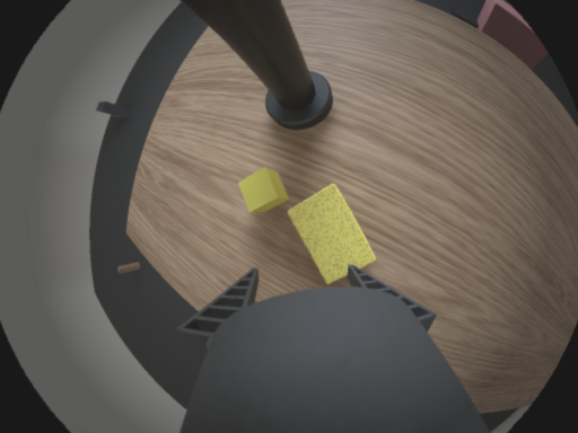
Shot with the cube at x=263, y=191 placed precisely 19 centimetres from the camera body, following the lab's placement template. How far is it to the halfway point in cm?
9.5 centimetres
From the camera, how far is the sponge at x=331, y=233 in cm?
17 centimetres
